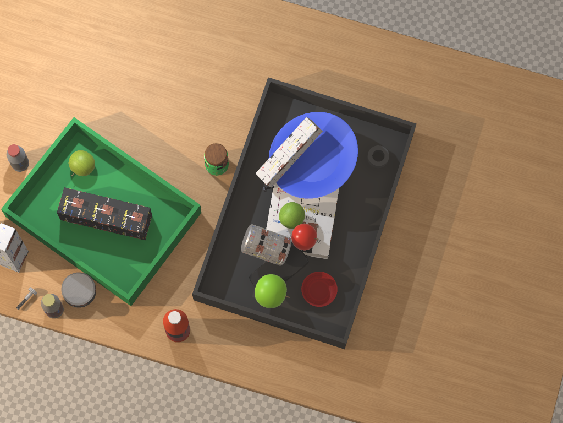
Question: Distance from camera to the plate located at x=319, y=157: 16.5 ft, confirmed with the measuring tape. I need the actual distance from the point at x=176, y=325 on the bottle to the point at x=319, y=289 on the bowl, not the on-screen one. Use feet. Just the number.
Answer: 1.6

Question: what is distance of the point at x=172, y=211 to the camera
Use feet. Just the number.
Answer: 16.6

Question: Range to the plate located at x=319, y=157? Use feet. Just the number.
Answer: 16.5

